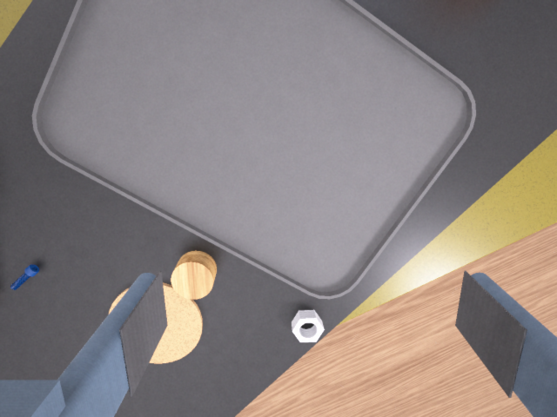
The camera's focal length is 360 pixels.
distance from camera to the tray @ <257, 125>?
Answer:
28.7 cm
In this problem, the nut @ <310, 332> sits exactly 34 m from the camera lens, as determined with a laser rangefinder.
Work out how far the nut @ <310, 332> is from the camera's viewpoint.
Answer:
It looks closer to 34.3 cm, so I'd double-check that 34 m.
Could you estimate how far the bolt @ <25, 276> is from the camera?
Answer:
31.3 cm
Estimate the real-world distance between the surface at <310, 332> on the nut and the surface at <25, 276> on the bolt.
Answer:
25.9 cm
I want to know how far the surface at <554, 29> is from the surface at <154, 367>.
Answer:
45.4 cm
